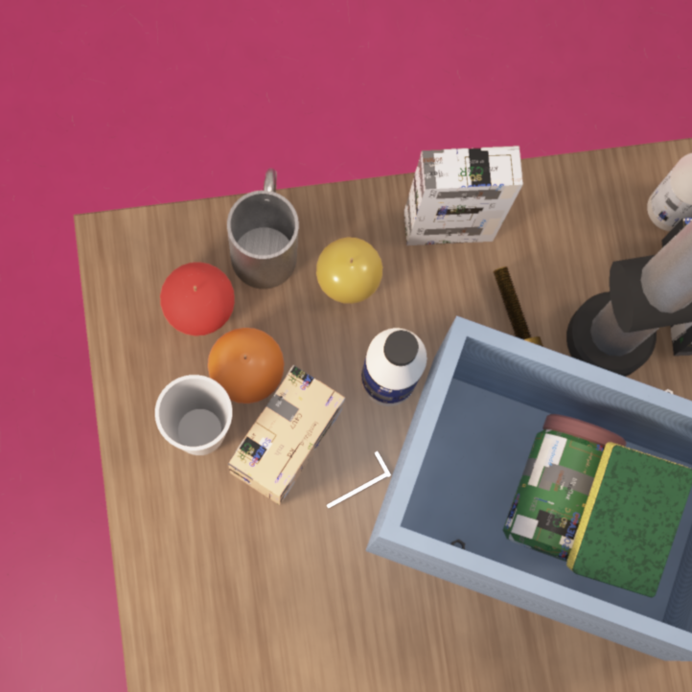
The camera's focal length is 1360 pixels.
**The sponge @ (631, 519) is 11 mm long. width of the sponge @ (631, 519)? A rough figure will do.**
Approx. 8 centimetres

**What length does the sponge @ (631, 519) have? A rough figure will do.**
I think there's been a mix-up: it looks like 11 centimetres, not 11 mm.

